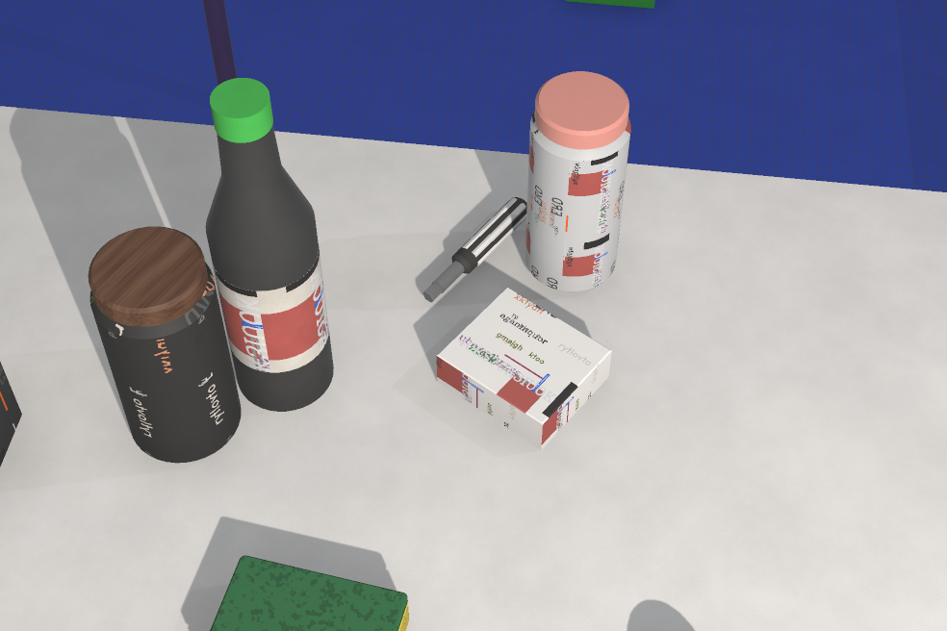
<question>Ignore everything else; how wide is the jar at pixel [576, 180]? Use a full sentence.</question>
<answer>The true width of the jar at pixel [576, 180] is 5.8 cm.</answer>
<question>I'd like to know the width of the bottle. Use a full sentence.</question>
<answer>The span of the bottle from edge to edge is 5.8 cm.</answer>
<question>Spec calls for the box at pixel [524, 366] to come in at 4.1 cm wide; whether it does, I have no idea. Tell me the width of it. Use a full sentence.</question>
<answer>The width of the box at pixel [524, 366] is 8.6 cm.</answer>
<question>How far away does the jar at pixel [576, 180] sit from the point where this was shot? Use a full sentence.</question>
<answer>The z-distance from the camera to the jar at pixel [576, 180] is 86.4 cm.</answer>
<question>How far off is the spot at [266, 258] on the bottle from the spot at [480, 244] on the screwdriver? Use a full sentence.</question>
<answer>Measured in 3D, the distance from the spot at [480, 244] on the screwdriver to the spot at [266, 258] on the bottle is 20.8 cm.</answer>
